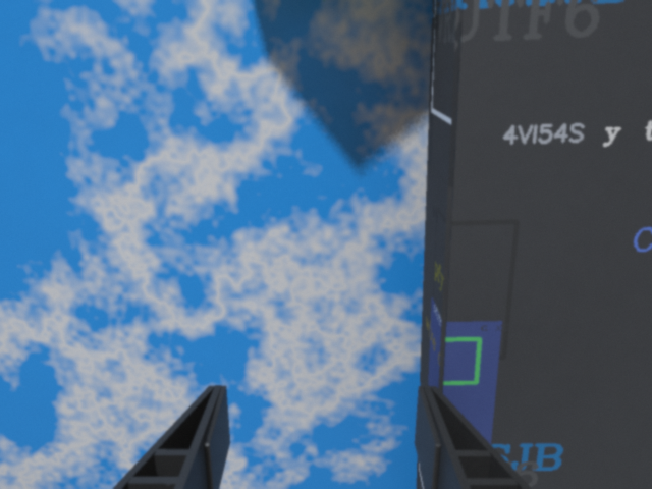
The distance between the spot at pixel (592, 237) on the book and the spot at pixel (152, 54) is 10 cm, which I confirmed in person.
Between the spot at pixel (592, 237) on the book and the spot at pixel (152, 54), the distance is 10 cm.
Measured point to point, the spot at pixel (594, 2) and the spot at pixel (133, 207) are 11 cm apart.
